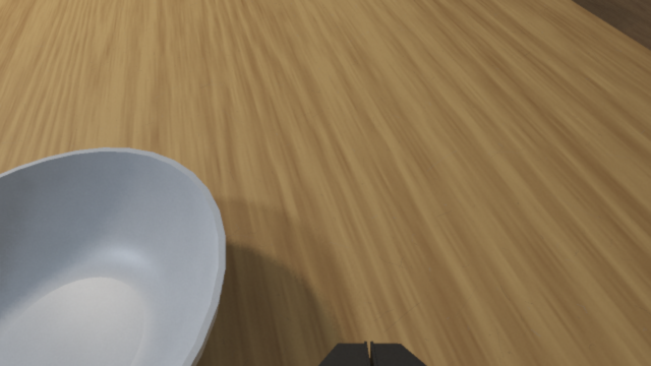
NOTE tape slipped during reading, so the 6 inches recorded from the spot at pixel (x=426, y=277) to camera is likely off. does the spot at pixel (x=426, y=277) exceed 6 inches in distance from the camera yes
